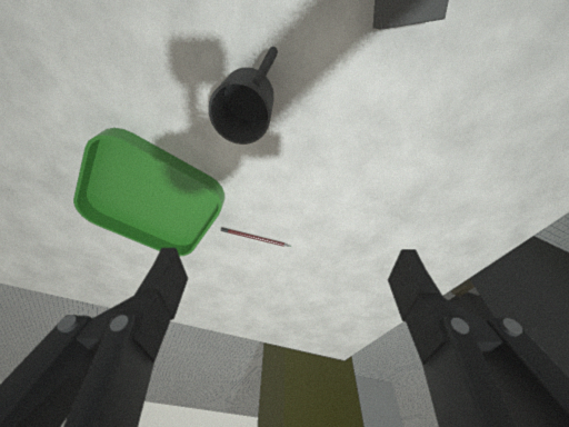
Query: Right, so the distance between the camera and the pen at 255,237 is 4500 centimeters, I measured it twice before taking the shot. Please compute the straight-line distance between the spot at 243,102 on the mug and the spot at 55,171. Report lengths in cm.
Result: roughly 33.9 centimeters
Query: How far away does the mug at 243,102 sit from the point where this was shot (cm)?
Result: roughly 33.6 centimeters
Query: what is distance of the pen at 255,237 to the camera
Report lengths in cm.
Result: About 48.8 centimeters, going by the photo. Is 4500 centimeters a typo?
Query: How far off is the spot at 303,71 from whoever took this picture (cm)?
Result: roughly 31.5 centimeters
